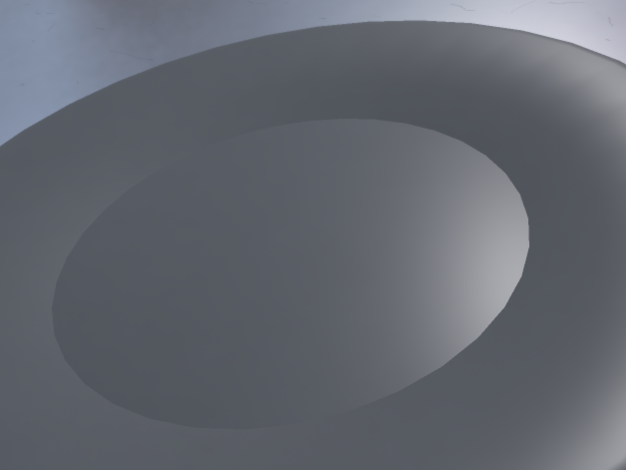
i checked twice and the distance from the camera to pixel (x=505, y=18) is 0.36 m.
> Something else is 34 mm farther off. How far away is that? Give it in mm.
394 mm.
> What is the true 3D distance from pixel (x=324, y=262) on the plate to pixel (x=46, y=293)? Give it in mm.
Approx. 89 mm.
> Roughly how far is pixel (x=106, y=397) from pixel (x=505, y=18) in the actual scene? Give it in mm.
Approx. 251 mm.
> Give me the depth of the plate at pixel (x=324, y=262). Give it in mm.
Approx. 237 mm.
